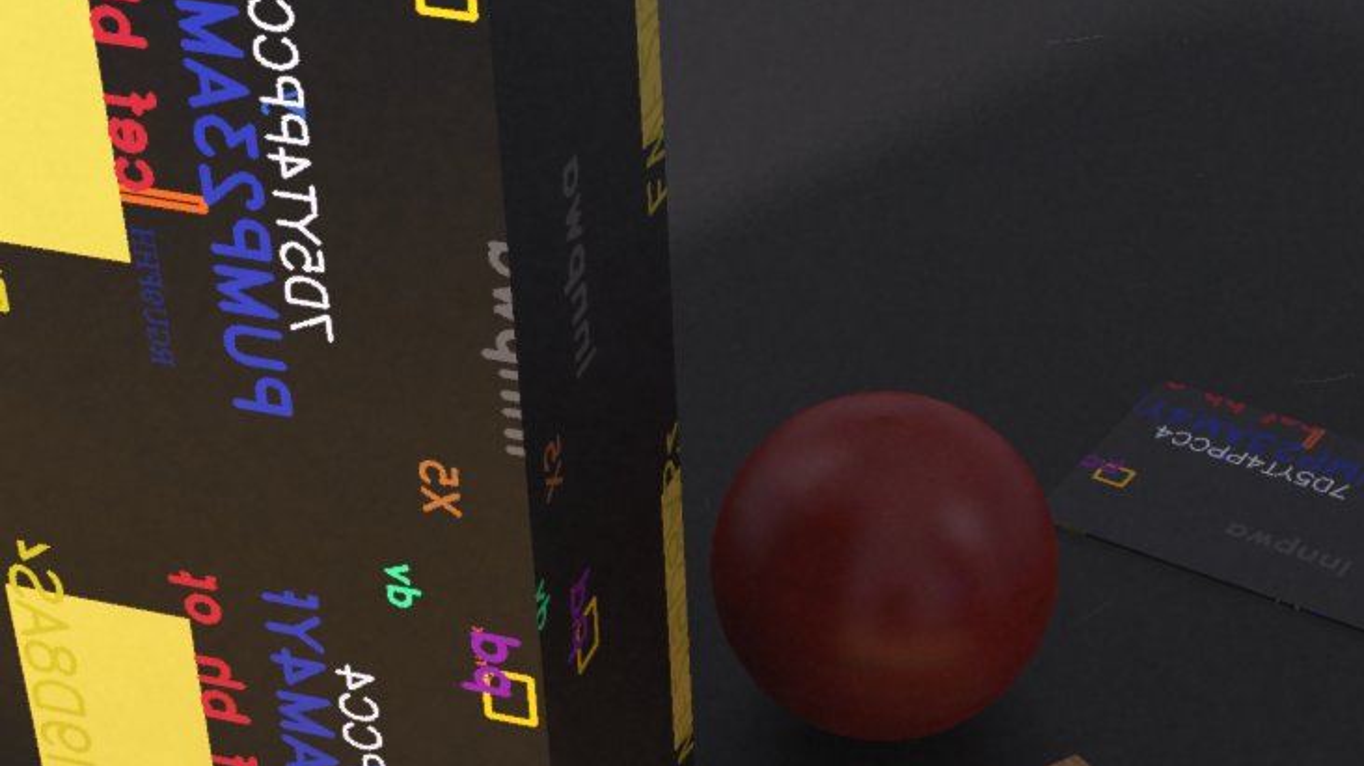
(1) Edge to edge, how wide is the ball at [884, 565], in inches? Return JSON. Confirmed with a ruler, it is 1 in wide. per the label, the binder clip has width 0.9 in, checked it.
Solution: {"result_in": 1}
